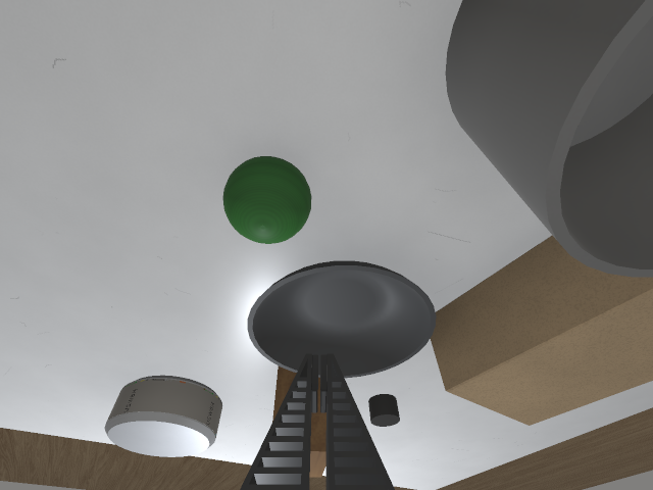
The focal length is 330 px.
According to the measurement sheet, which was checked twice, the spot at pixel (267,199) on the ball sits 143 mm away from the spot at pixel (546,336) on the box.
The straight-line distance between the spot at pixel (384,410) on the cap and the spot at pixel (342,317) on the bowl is 122 mm.
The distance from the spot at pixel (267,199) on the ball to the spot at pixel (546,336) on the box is 143 mm.
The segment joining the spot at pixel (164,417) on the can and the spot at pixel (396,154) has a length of 242 mm.
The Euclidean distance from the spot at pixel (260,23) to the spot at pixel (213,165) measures 60 mm.
